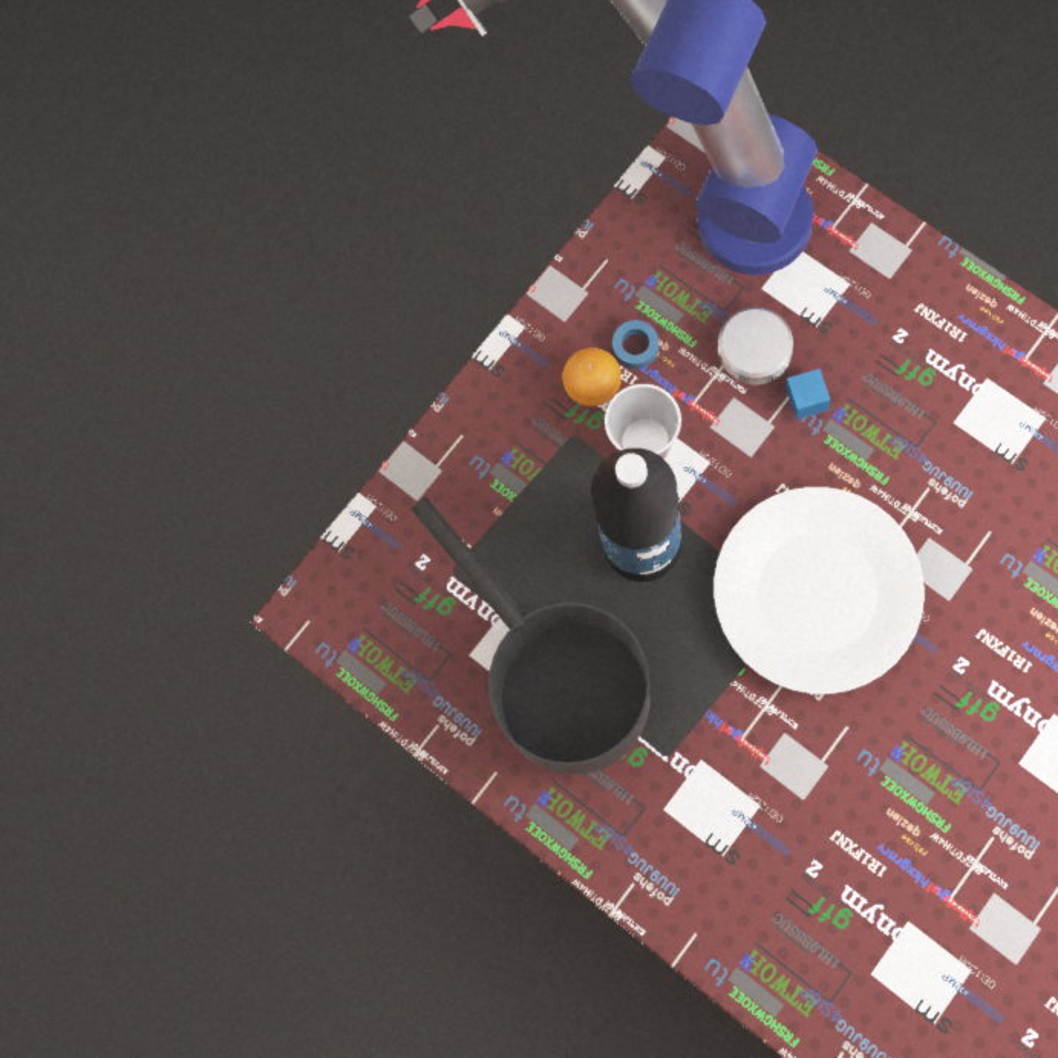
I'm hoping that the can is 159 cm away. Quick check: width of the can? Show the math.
Distance from the camera ~ 234.9 cm
Edge pixels: (718, 346), (792, 346)
Size in pixels = 792 - 718 = 74 px
Focal length ~ 2060 px
Real size = distance from the camera * size in pixels / focal length = 234.9 * 74 / 2060 = 8.4 cm
